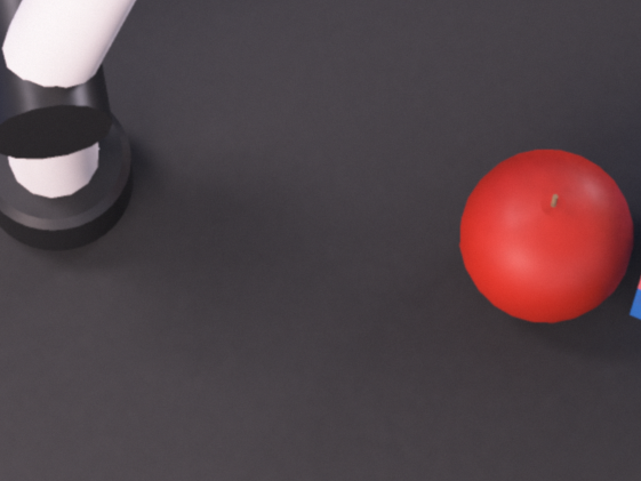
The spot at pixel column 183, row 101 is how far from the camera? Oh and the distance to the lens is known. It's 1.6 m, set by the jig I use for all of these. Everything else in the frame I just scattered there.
1.6 m
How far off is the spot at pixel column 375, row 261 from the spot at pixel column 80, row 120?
0.2 m
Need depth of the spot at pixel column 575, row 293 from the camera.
1.5 m
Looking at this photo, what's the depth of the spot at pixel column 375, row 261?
1.57 m
